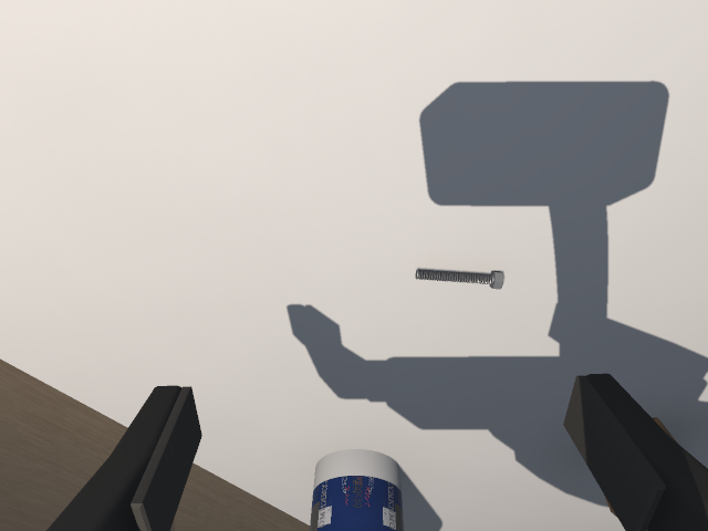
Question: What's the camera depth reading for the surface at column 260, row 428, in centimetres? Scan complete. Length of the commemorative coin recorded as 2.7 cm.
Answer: 24.6 cm

